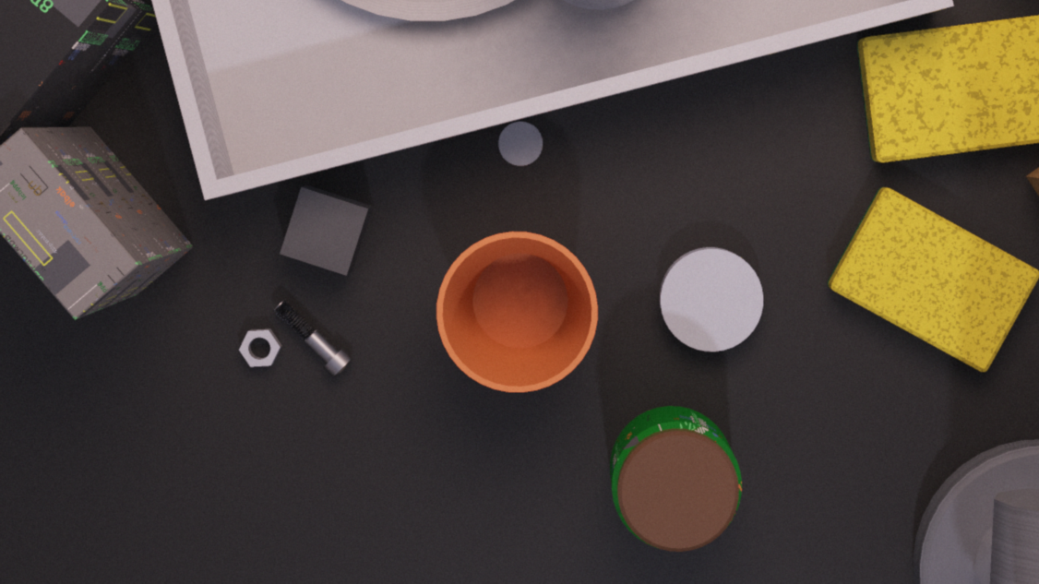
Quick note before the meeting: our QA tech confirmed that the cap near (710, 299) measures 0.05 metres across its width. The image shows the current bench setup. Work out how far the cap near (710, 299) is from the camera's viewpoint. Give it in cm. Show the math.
Real size = 5.0 cm (from the question)
Edges: (660, 299), (762, 299)
Size in the image = 762 - 660 = 102 px
Focal length ≈ 2610 px
Depth = focal length · real size / size in the image = 2610 · 5.0 / 102 = 127.9 cm
